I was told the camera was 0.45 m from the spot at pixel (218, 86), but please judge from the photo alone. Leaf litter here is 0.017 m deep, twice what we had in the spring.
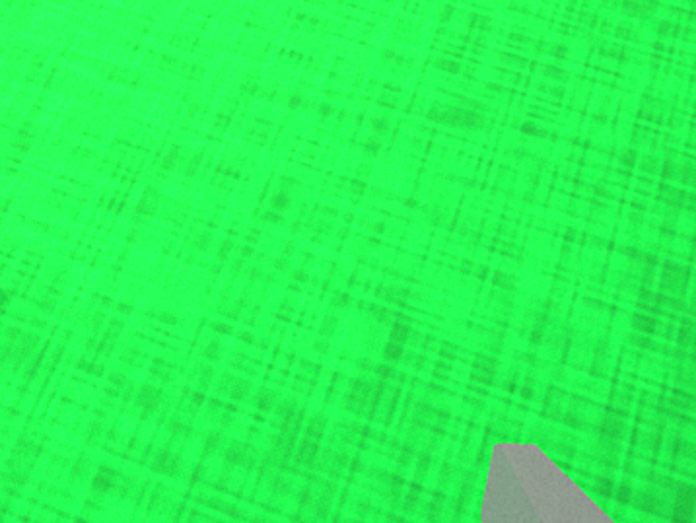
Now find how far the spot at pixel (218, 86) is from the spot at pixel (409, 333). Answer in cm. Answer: 15.6
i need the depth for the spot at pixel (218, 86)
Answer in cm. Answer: 34.3
